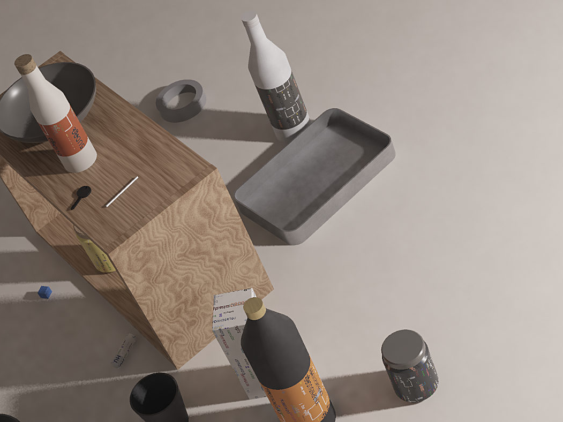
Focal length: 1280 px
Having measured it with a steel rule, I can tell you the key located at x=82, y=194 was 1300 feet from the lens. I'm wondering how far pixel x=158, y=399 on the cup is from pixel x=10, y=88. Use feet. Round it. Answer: 2 feet
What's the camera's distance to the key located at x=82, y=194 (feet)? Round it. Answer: About 7 feet, going by the photo. Is 1300 feet a typo?
